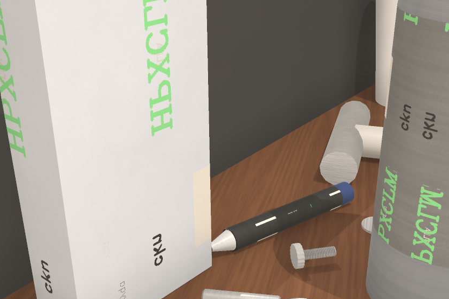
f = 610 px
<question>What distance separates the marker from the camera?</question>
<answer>37.8 centimetres</answer>
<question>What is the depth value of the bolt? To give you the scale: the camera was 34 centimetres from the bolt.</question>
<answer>34 centimetres</answer>
